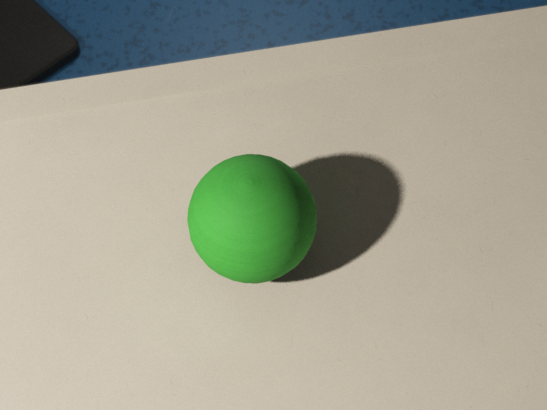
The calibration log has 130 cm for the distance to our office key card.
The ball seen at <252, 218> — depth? About 40.3 cm
